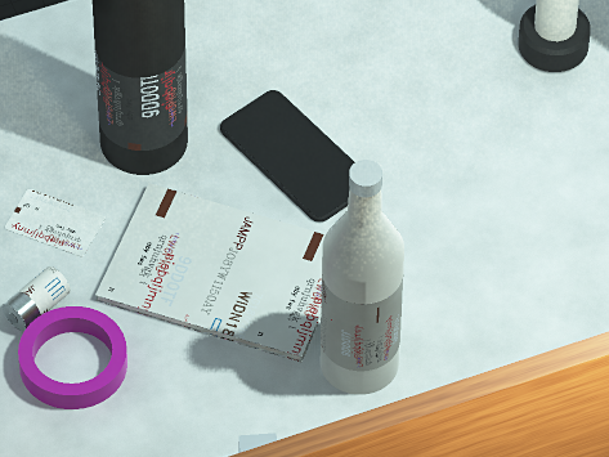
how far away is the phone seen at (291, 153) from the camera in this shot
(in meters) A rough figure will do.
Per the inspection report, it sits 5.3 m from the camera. 5.3
